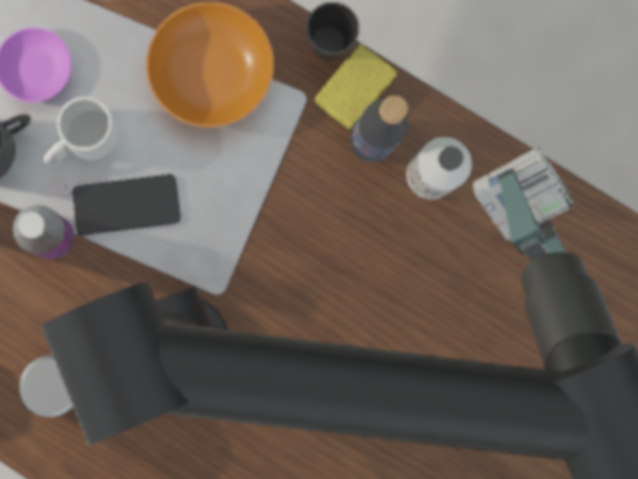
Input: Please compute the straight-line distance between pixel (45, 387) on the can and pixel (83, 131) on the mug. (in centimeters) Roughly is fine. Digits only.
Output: 36
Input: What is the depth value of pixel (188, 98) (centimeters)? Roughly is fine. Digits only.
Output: 162
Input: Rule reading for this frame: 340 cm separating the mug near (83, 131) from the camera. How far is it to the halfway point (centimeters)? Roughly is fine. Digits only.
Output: 170
